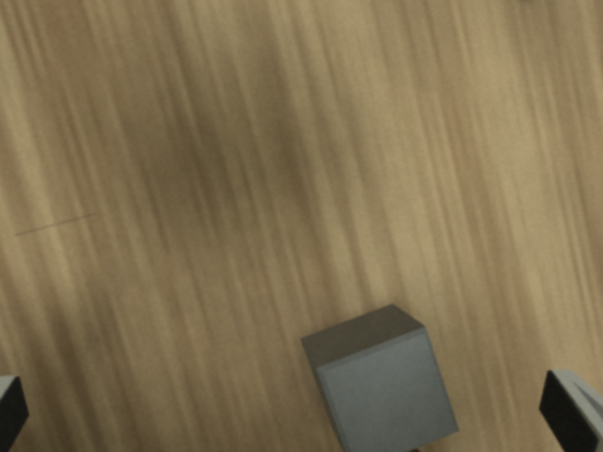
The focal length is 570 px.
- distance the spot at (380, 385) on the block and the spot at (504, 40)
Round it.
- approx. 11 centimetres
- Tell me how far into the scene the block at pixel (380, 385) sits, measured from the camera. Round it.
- approx. 15 centimetres
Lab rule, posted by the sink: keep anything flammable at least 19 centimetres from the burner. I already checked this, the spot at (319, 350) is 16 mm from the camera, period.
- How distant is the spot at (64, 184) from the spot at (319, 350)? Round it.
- approx. 9 centimetres
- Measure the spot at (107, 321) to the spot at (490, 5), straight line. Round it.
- approx. 15 centimetres
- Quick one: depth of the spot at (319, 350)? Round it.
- 16 mm can't be right. It looks like about 16 centimetres.
